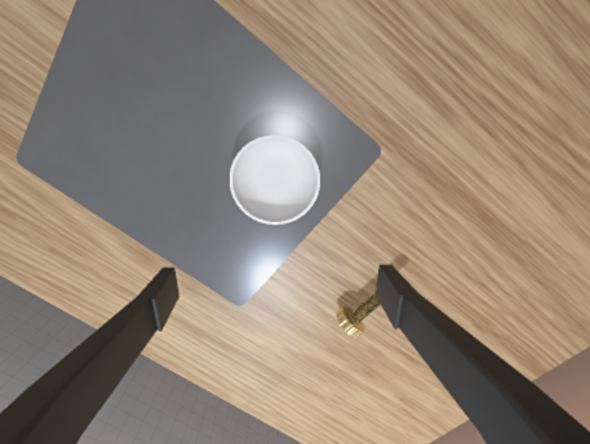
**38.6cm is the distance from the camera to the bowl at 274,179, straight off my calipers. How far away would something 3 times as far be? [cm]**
115.8cm

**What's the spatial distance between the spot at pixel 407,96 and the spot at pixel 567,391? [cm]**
~59.7cm

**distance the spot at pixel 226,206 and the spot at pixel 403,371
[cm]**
~43.3cm

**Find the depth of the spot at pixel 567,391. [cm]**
~54.1cm

